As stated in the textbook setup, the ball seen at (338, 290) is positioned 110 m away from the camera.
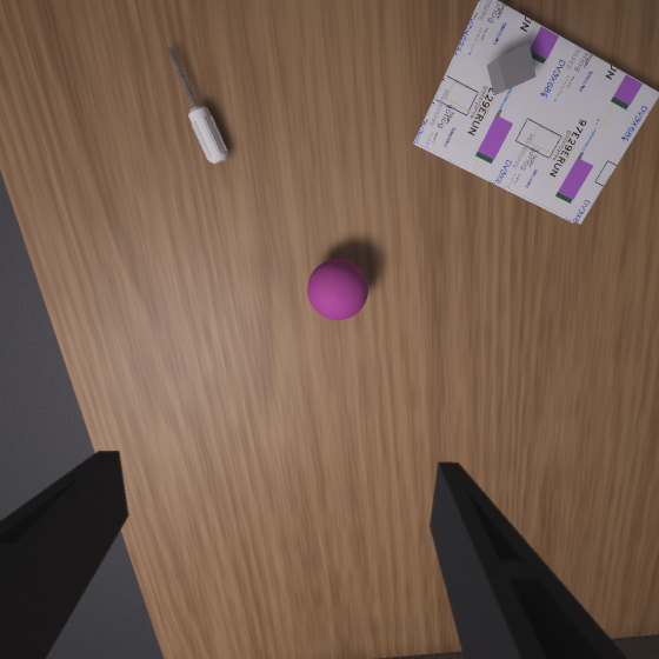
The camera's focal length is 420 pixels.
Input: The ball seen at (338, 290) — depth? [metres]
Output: I think there's been a mix-up: it looks like 0.365 m, not 110 m.
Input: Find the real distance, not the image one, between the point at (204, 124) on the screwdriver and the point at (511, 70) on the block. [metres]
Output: Approximately 0.249 m.
